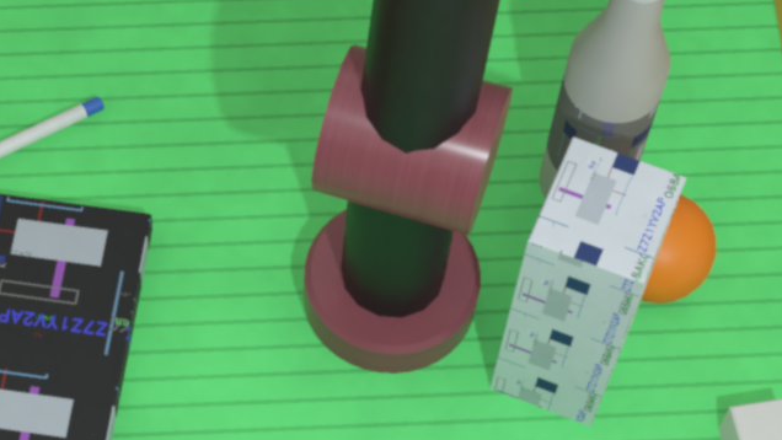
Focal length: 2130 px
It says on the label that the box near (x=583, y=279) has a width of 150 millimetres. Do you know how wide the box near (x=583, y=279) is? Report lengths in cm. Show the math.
Physical size: about 15.0 cm, as given
There's nothing to calculate: the width is 15.0 cm.
